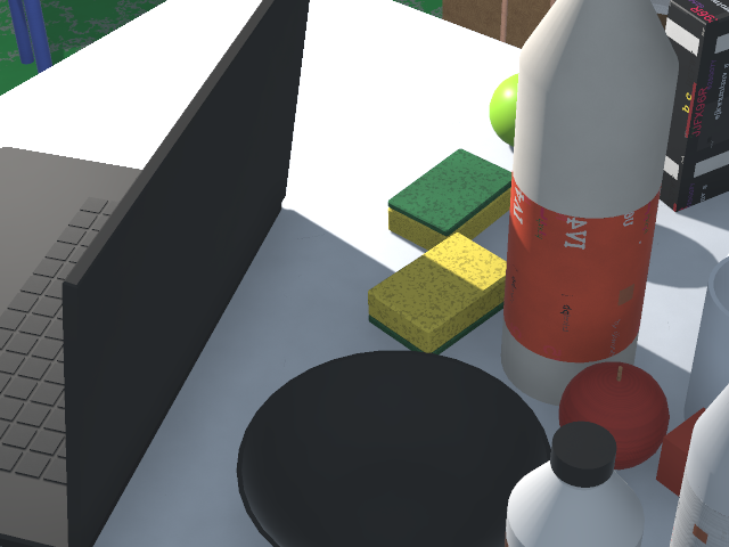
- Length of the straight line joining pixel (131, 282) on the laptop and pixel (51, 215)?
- 329 millimetres
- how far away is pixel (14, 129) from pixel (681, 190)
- 541 millimetres
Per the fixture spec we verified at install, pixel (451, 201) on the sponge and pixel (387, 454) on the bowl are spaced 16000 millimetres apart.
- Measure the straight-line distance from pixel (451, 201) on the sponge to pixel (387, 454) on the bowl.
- Roughly 231 millimetres. The 16000 millimetres figure must have the wrong number or unit.
